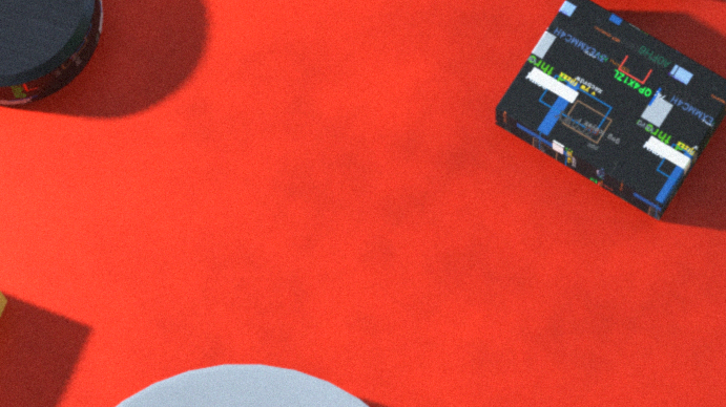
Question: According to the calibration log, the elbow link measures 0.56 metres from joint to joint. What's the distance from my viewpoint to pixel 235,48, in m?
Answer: 1.33

